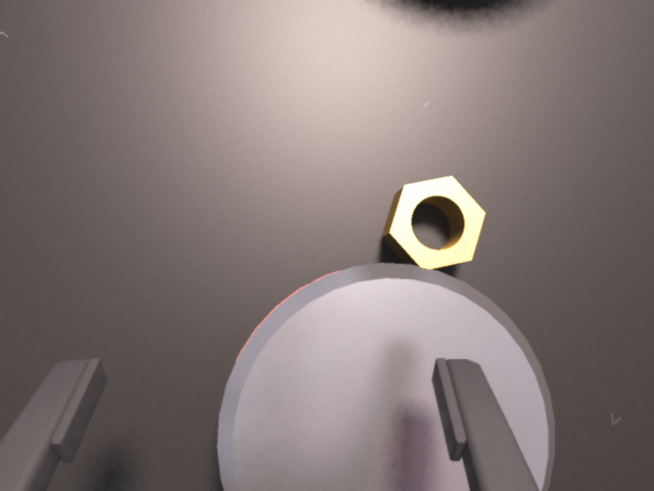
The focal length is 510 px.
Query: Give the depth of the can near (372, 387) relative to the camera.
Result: Looks like 12.2 cm.
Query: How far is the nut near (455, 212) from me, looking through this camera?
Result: Somewhere near 15.6 cm.
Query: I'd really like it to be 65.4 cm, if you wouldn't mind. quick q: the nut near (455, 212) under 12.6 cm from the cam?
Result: no
